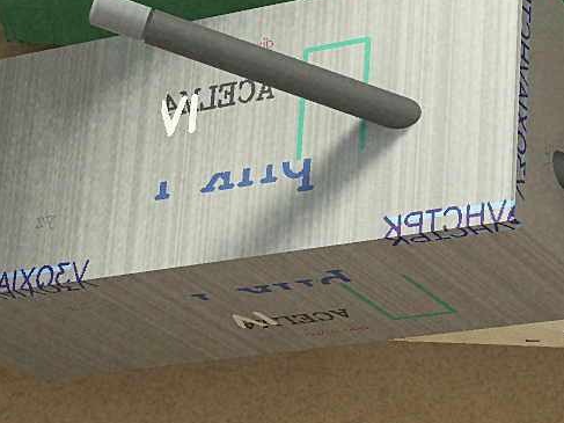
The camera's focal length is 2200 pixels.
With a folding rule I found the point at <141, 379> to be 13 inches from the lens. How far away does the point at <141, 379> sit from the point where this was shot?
13 inches.
